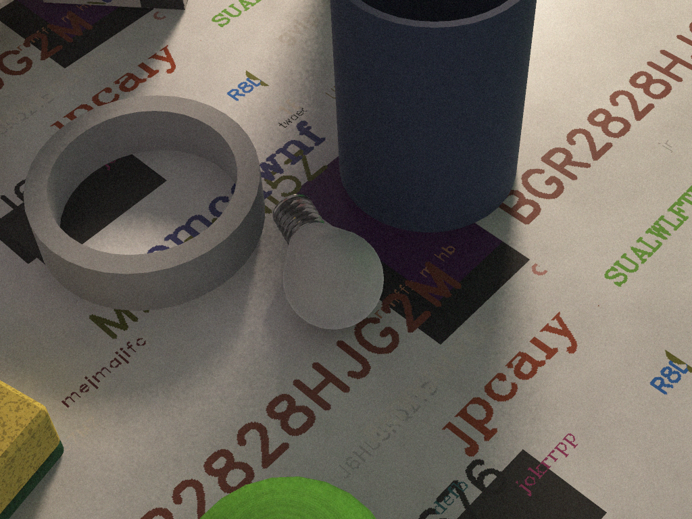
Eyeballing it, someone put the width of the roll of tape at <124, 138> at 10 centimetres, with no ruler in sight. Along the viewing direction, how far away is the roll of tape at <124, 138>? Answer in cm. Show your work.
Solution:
Real size ≈ 9.2 cm
Opposite edges: (36, 239), (259, 165)
Apparent size = √((259 - 36)² + (239 - 165)²) = 235 px
Focal length ≈ 1220 px
Depth = focal length · real size / apparent size = 1220 · 9.2 / 235 = 47.8 cm
